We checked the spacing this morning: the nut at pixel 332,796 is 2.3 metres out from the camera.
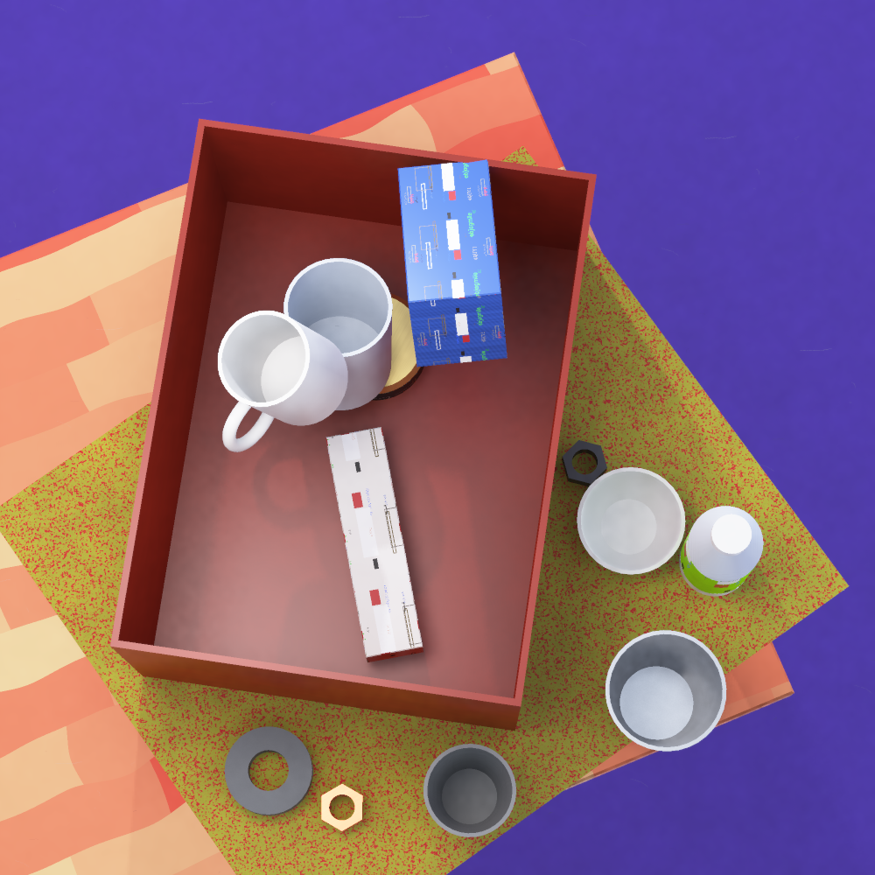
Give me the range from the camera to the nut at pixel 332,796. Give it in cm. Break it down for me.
Depth ≈ 230.0 cm (your figure)
No estimate is needed, so the answer is 230.0 cm.
